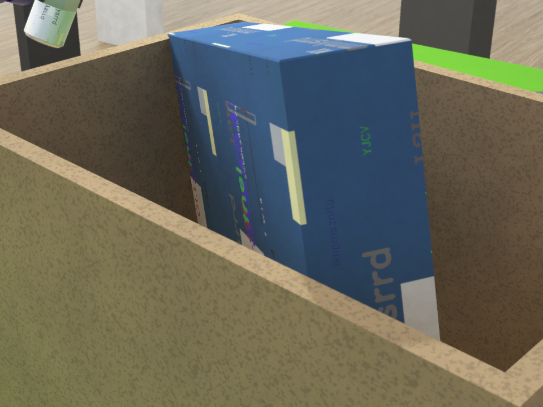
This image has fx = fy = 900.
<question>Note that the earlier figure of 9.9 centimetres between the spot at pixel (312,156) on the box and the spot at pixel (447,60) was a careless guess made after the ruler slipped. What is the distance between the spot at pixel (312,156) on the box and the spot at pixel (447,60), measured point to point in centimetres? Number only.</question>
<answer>96.6</answer>
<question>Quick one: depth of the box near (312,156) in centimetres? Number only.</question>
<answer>36.3</answer>
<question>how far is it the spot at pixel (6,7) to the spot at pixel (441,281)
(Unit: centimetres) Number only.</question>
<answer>433.5</answer>
